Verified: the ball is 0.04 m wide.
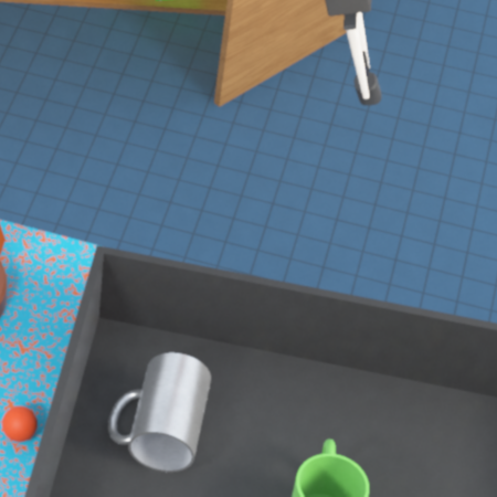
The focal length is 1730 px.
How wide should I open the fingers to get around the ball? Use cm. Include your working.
Actual span ≈ 4.0 cm, as given
There's nothing to calculate: the width is 4.0 cm.
